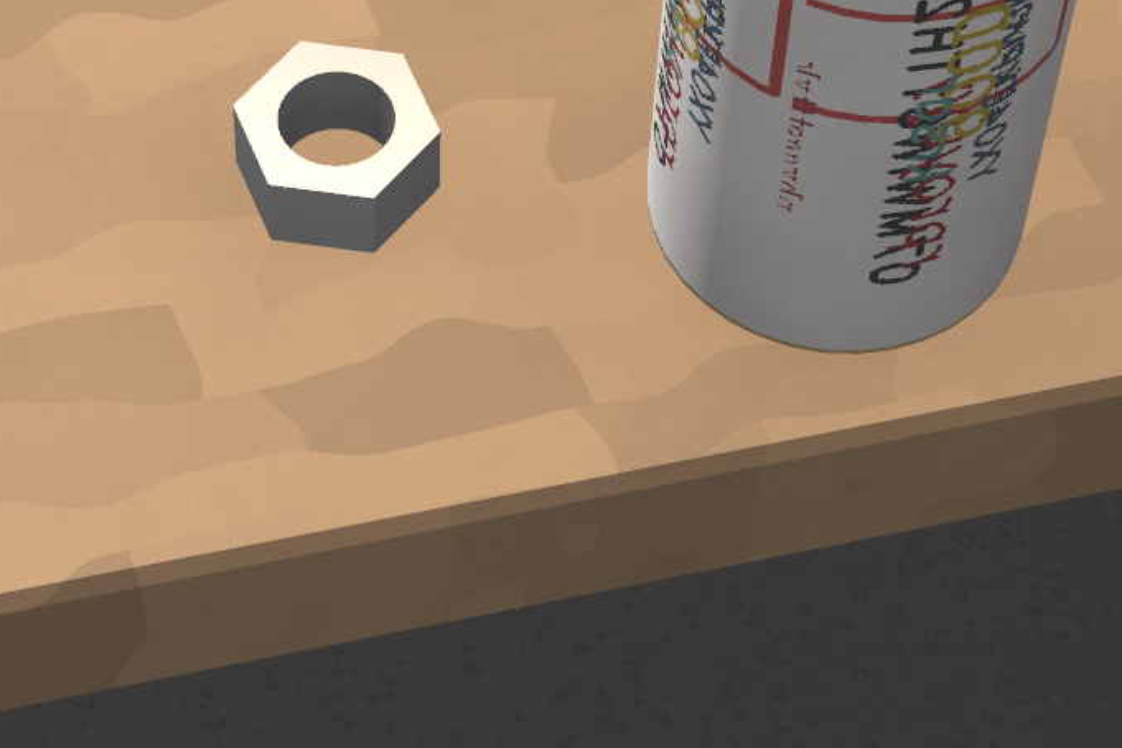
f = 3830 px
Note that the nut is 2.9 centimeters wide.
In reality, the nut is 2.9 centimeters wide.
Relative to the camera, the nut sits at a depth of 55 centimeters.
